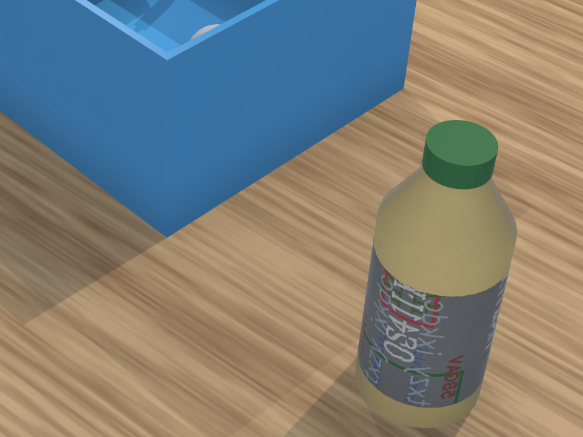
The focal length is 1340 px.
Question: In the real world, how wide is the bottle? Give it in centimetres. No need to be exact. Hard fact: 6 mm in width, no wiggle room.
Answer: About 6 centimetres, going by the photo. Is 6 mm a typo?

